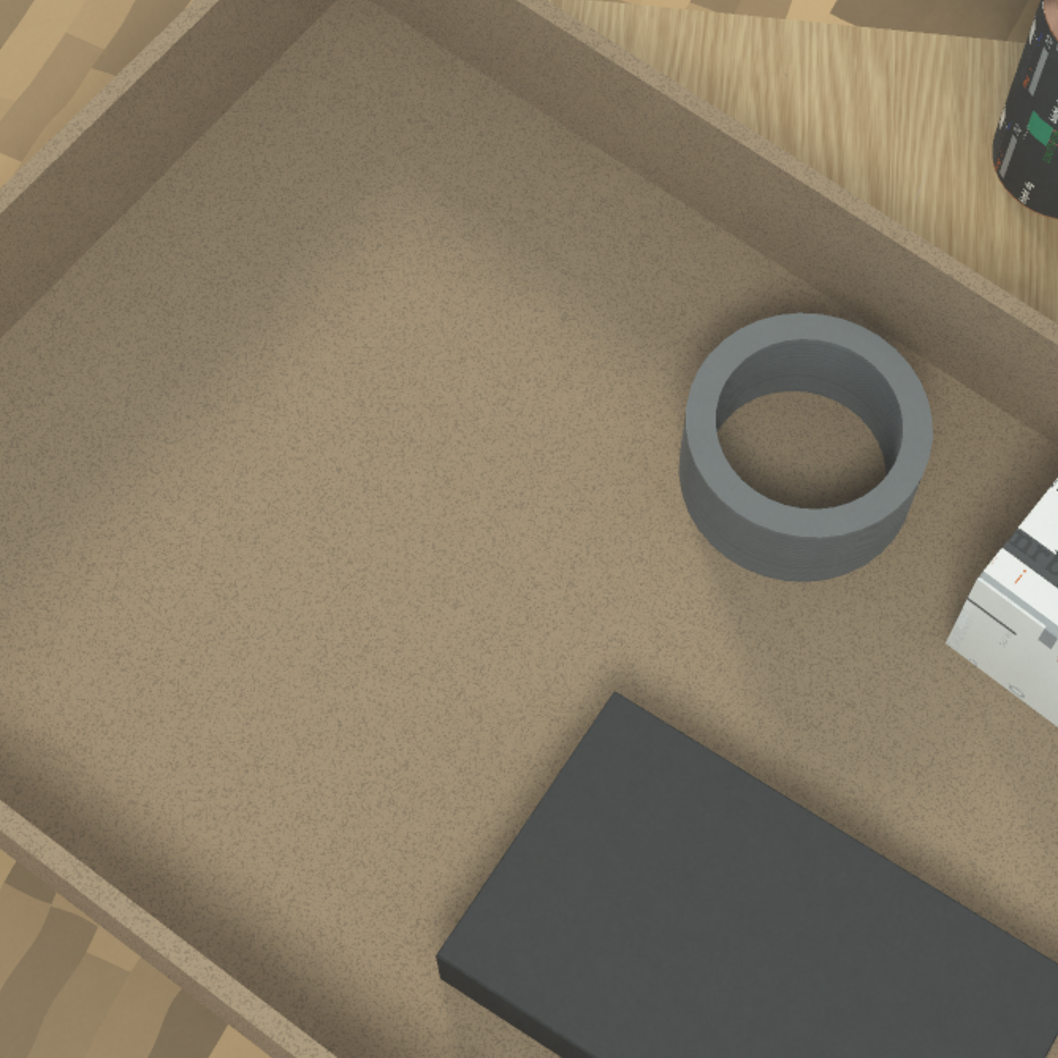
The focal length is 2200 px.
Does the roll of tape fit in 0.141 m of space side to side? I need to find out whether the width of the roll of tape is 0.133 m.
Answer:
Yes.
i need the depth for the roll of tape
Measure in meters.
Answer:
About 0.925 m.
